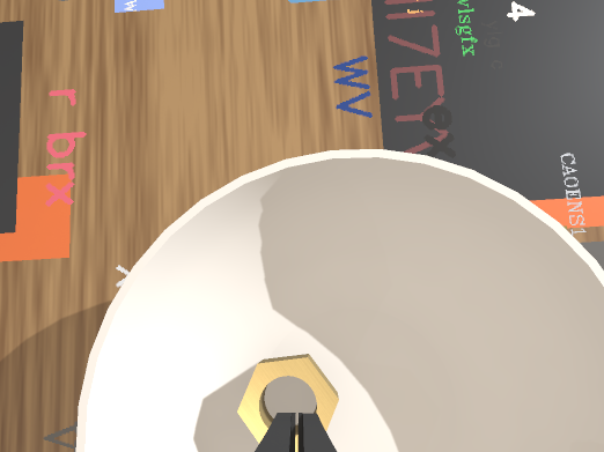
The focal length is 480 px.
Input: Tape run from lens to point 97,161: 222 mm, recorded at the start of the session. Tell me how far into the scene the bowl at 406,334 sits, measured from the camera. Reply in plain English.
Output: Along the camera's viewing axis, the bowl at 406,334 is 198 mm out.
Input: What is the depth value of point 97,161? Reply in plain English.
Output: In camera coordinates, point 97,161 has a depth of 222 mm.
